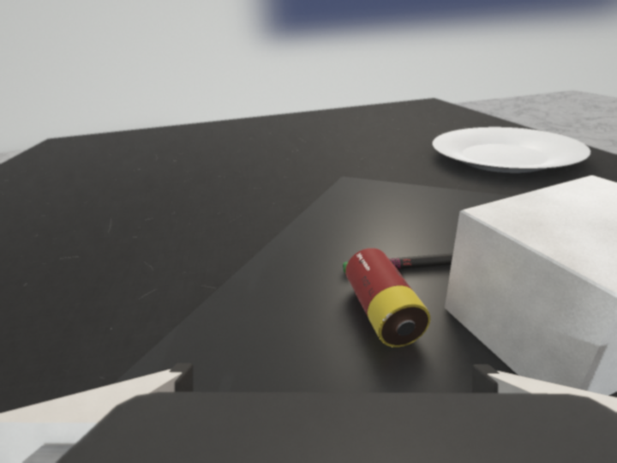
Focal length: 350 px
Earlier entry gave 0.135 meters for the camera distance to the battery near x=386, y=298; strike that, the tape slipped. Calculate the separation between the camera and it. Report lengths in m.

0.164 meters

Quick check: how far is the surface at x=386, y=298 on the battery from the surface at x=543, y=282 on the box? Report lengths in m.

0.062 meters

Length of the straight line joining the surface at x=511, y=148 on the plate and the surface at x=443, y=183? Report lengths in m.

0.129 meters

